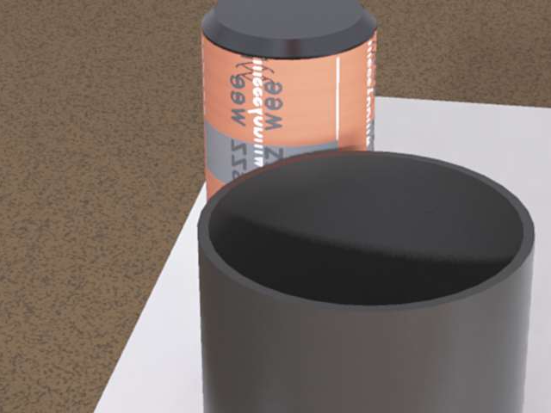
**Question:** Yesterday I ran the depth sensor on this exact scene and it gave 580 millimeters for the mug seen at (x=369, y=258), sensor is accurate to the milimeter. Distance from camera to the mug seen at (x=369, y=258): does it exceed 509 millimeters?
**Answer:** Yes.

